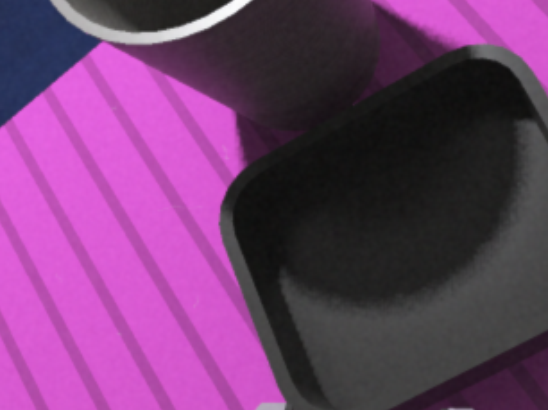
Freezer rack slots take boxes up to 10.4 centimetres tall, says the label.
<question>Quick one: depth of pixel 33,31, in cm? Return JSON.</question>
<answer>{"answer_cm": 147.4}</answer>
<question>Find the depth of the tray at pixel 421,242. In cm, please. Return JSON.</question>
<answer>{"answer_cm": 24.9}</answer>
